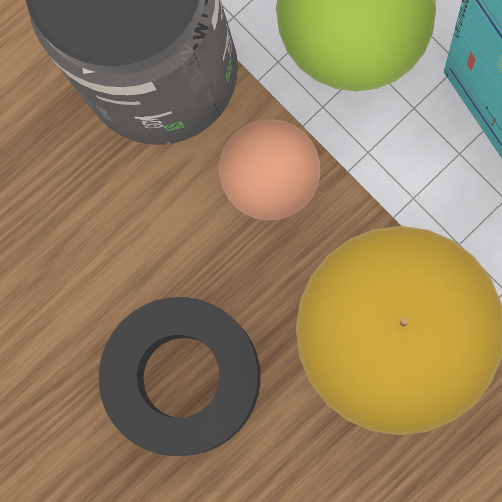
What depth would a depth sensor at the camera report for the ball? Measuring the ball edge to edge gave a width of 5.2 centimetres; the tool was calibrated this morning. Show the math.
True span = 5.2 cm (your figure)
Edge pixels: (219, 169), (320, 169)
Apparent span = 320 - 219 = 101 px
Focal length: about 1440 px
Depth = focal length * true span / apparent span = 1440 * 5.2 / 101 = 74.1 cm
